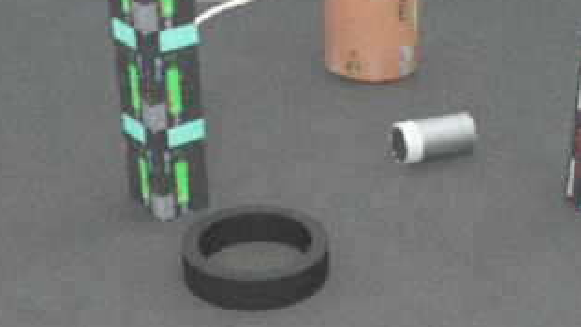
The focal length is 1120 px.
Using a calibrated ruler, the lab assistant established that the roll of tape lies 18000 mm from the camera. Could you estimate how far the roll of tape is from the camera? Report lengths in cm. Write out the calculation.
18000 mm can't be right, so I'll go by the picture.
Physical size ≈ 9.4 cm
Edge pixels: (182, 258), (328, 258)
Size in pixels = 328 − 182 = 146 px
Depth = focal length × physical size ÷ size in pixels = 1120 × 9.4 ÷ 146 = 72.1 cm
